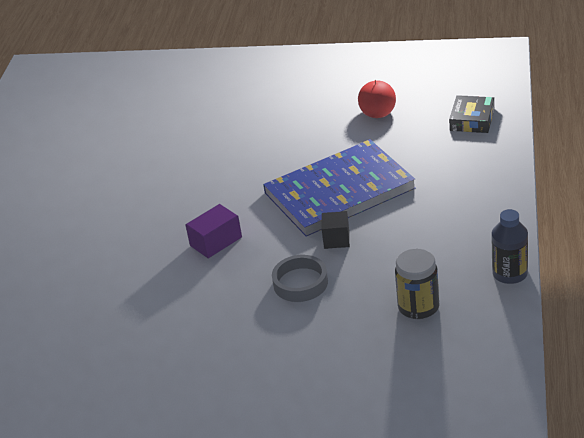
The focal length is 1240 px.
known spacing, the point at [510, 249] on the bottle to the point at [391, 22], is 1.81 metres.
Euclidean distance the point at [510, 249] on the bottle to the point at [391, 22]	1.81 metres
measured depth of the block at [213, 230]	1.52 metres
